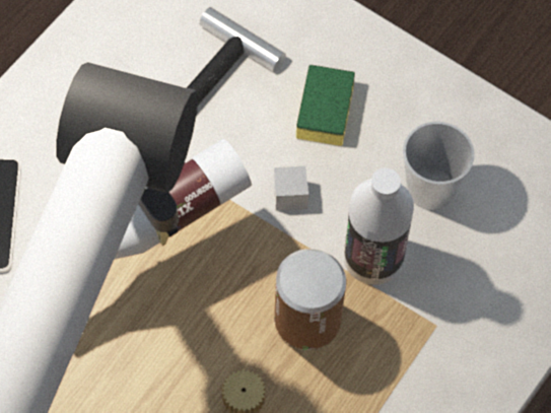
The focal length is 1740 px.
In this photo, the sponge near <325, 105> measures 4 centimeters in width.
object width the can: 5 centimeters.
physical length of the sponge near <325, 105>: 7 centimeters.
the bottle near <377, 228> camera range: 132 centimeters.
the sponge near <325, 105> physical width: 4 centimeters.
